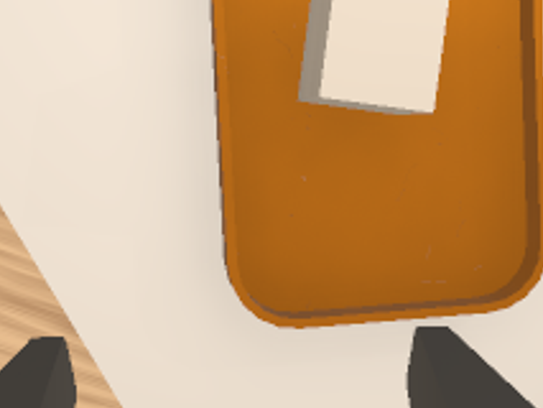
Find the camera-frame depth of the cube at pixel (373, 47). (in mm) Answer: 284 mm
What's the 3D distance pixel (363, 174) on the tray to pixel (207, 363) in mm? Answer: 98 mm
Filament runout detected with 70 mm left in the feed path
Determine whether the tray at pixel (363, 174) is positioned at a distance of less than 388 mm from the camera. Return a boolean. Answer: true
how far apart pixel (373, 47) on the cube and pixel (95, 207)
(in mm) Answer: 123 mm
